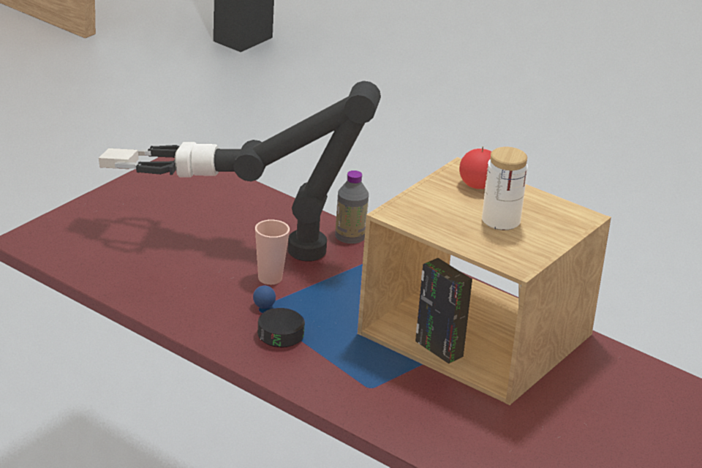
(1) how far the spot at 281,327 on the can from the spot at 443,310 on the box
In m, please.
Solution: ~0.3m.
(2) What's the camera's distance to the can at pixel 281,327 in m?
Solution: ~2.98m.
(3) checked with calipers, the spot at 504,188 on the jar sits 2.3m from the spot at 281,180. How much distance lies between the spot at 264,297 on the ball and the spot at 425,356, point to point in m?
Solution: ~0.32m.
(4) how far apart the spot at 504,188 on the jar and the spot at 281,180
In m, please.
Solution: 2.3m.
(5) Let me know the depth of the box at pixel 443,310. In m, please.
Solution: ~2.91m.
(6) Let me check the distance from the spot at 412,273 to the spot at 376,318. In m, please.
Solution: ~0.12m.
